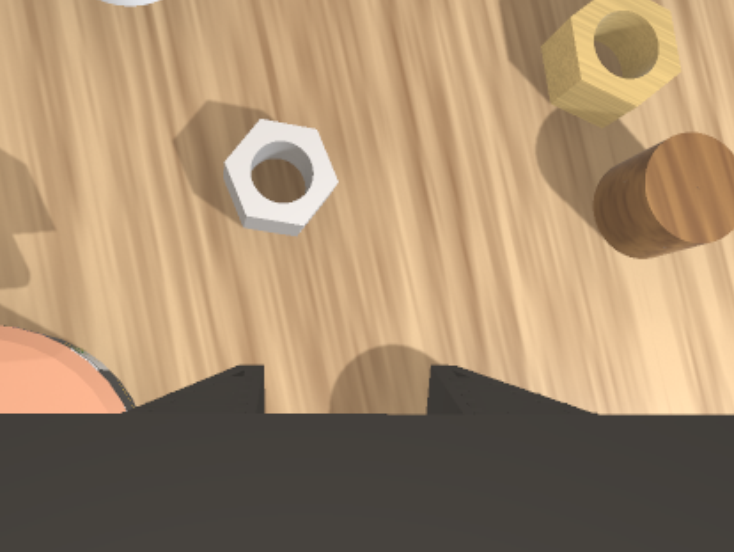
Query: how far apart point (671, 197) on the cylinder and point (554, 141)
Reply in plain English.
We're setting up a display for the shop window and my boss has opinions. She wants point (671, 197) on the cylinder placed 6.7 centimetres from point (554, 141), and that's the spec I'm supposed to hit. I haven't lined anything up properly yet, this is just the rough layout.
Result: 4.7 centimetres
